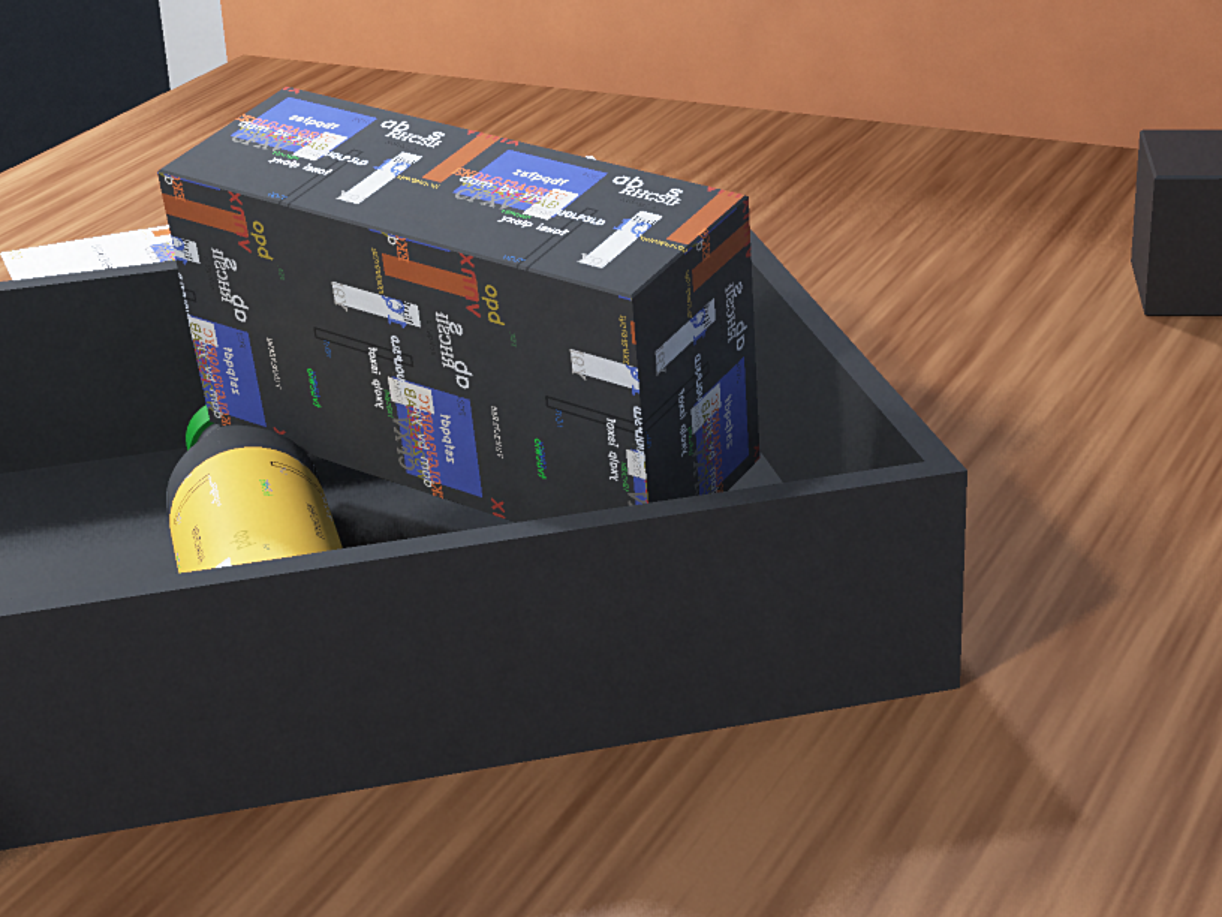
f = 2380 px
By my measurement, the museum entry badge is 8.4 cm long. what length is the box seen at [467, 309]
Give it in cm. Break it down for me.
Depth ≈ 77.4 cm
Opposite edges: (174, 250), (756, 388)
Size in the image = sqrt((756 - 174)^2 + (388 - 250)^2) = 598 px
Physical size = depth * size in the image / focal length = 77.4 * 598 / 2380 = 19.4 cm
